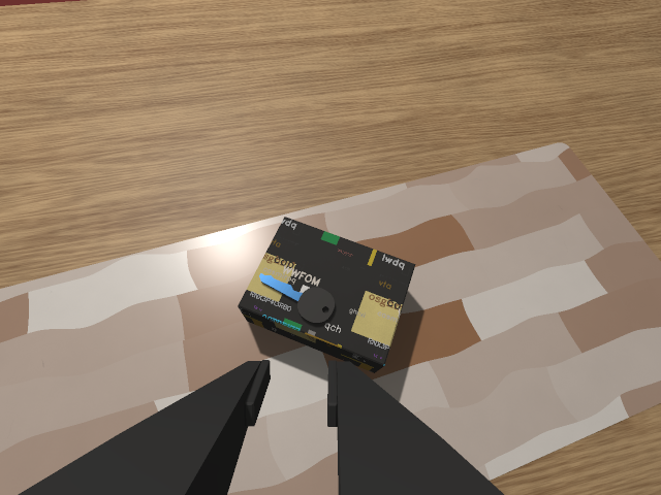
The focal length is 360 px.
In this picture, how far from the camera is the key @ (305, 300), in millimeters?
214 mm
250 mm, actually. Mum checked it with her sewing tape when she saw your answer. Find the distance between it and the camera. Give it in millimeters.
250 mm
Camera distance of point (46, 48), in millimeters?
418 mm
